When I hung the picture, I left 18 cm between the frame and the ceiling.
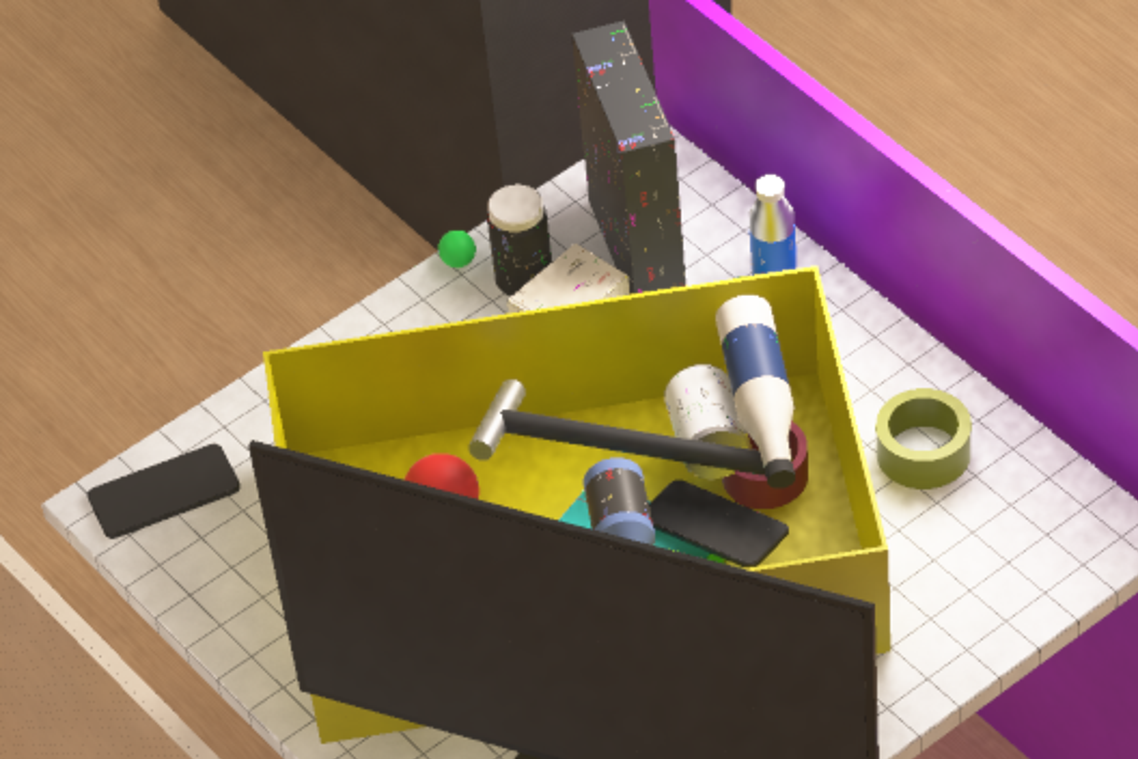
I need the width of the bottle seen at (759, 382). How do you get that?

Depth ~ 420.2 cm
Endpoints: (733, 398), (788, 386)
Span in the image = sqrt((788 - 733)**2 + (398 - 386)**2) = 56 px
Focal length ~ 4010 px
True span = depth * span in the image / focal length = 420.2 * 56 / 4010 = 5.9 cm
